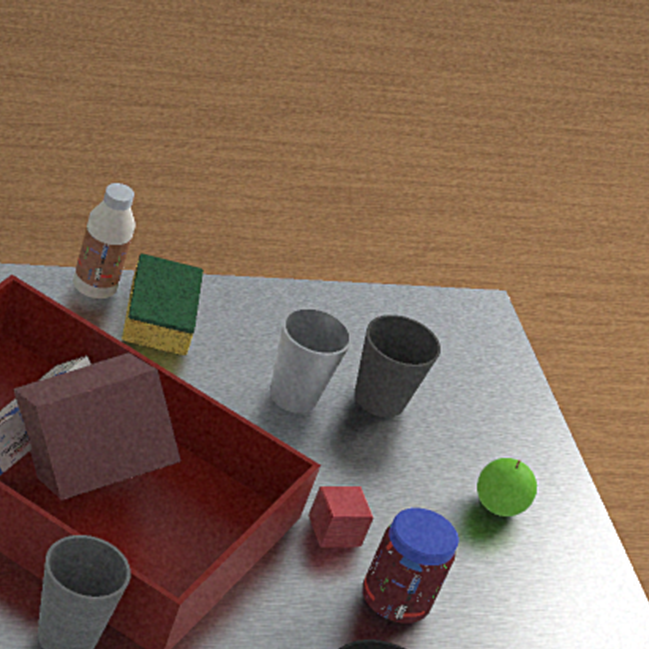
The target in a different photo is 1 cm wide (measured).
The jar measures 7 cm across.
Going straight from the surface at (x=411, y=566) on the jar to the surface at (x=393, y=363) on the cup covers 29 cm.
